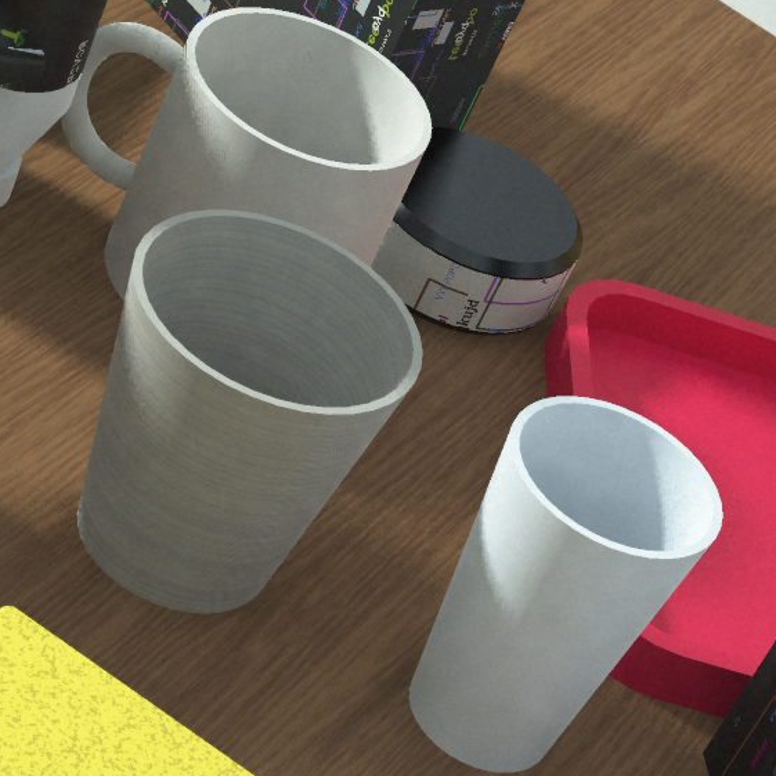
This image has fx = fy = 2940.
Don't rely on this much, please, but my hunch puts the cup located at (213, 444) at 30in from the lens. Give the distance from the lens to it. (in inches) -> 33.2
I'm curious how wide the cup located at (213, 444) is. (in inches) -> 3.1
